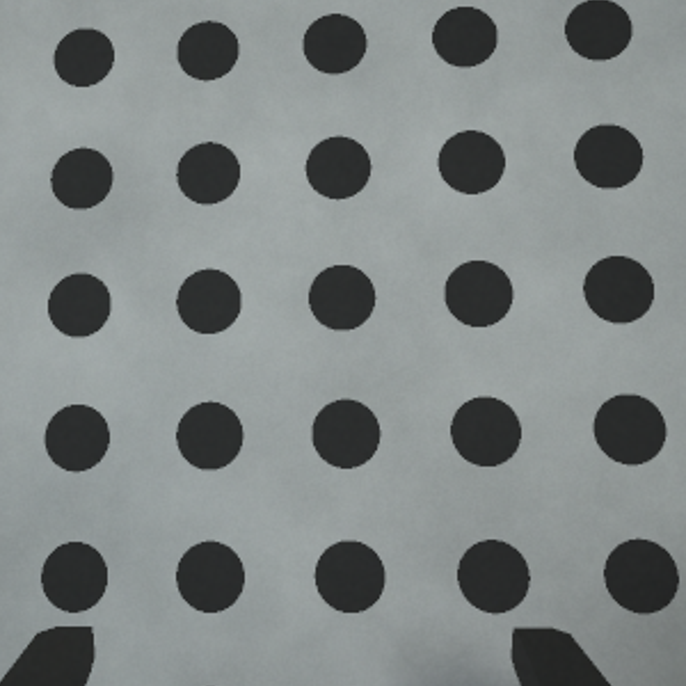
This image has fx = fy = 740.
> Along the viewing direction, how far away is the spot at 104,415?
0.226 m
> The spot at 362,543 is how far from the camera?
0.223 m
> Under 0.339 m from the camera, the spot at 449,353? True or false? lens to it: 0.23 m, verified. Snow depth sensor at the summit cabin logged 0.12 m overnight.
True
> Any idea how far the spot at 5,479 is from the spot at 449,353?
0.144 m
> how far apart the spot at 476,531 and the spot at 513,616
0.026 m
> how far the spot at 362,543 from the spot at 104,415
0.089 m
